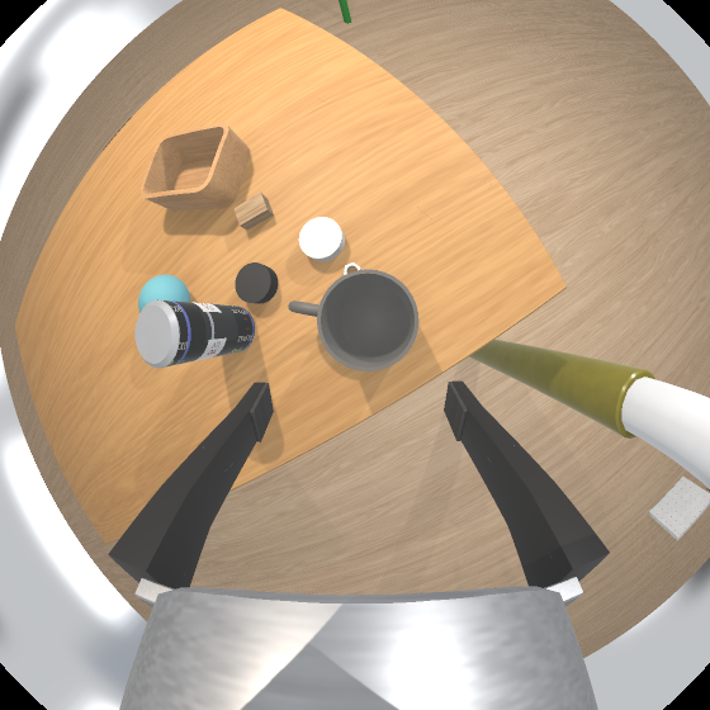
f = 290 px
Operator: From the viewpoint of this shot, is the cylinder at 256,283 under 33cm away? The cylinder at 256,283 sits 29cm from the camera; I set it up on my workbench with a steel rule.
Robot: Yes.
